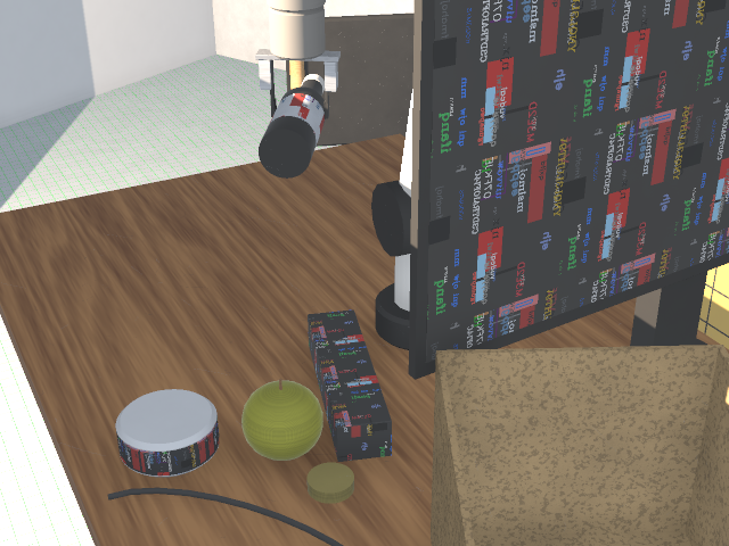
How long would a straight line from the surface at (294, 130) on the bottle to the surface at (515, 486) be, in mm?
About 535 mm

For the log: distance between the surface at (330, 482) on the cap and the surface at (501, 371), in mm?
About 196 mm

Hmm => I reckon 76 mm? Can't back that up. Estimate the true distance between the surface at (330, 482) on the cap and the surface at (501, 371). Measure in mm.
About 196 mm

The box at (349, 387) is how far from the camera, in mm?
About 913 mm

